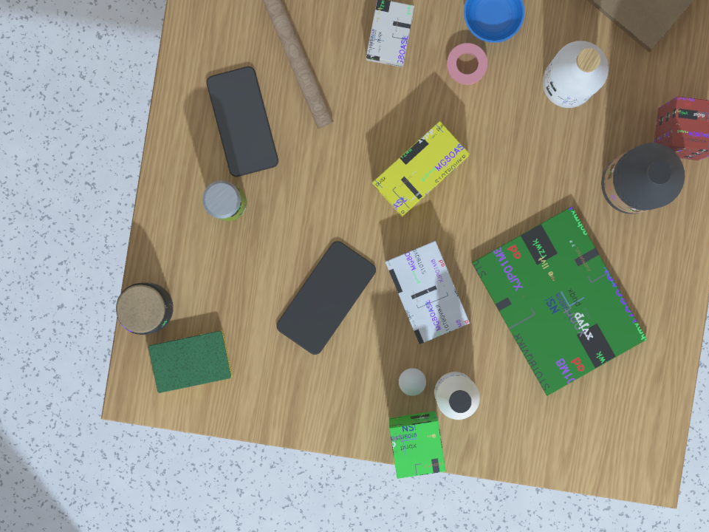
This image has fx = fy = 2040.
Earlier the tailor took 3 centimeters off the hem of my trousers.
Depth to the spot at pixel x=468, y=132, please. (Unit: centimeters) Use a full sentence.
The spot at pixel x=468, y=132 is at a depth of 296 cm.

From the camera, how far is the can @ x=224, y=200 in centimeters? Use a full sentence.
The distance from the camera to the can @ x=224, y=200 is 283 cm.

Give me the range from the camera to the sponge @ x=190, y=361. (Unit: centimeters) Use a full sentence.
The sponge @ x=190, y=361 has a depth from the camera of 293 cm.

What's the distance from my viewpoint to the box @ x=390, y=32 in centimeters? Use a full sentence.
In camera coordinates, the box @ x=390, y=32 has a depth of 291 cm.

